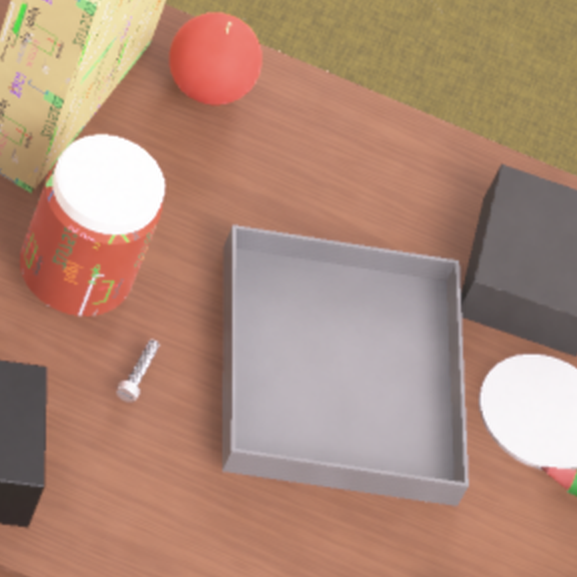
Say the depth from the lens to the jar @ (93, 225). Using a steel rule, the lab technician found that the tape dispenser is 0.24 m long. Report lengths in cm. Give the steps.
True size ~ 12.9 cm
Opposite edges: (58, 310), (126, 141)
Size in pixels = sqrt((126 - 58)**2 + (310 - 141)**2) = 182 px
Focal length ~ 3730 px
Depth = focal length * true size / size in pixels = 3730 * 12.9 / 182 = 264.4 cm
